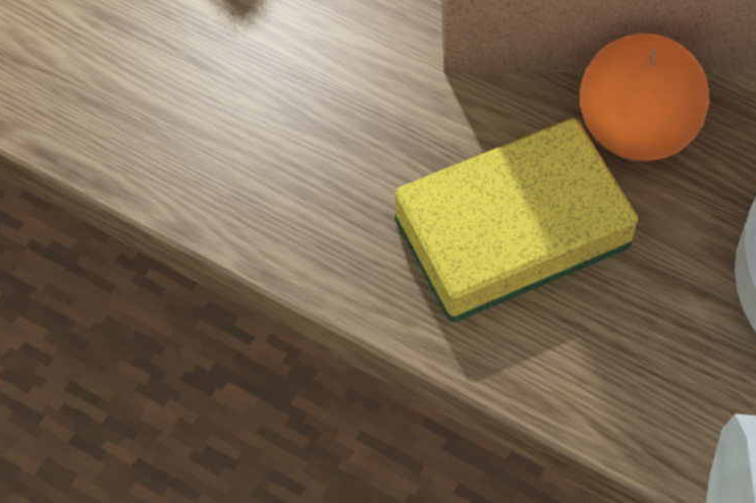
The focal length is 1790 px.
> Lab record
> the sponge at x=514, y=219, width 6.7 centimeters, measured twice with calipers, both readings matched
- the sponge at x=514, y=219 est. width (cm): 6.7
